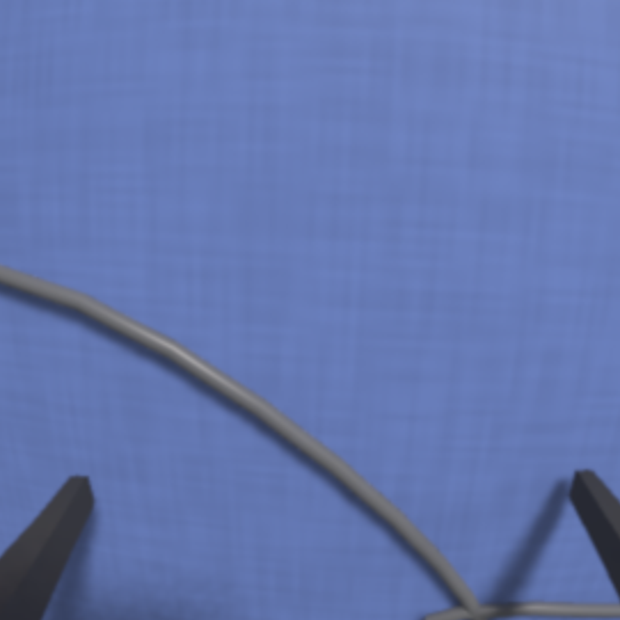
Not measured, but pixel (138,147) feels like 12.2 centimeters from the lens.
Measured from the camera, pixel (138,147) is 9.9 centimeters away.
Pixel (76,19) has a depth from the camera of 9.3 centimeters.
